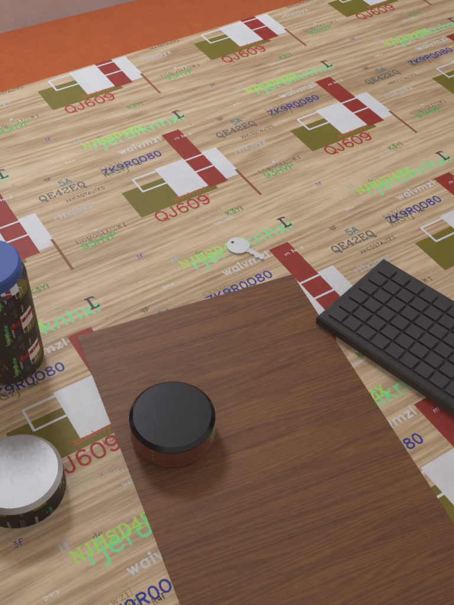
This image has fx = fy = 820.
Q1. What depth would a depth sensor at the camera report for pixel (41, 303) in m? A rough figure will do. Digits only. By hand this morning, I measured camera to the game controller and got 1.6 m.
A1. 0.95

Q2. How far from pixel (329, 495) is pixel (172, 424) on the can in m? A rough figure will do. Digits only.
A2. 0.17

